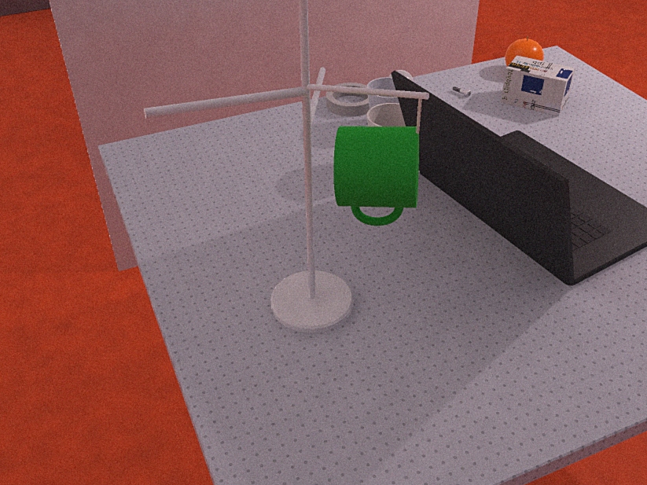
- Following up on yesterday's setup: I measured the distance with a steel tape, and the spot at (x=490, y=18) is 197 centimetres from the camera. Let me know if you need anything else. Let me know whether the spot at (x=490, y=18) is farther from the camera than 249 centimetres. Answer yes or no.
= no
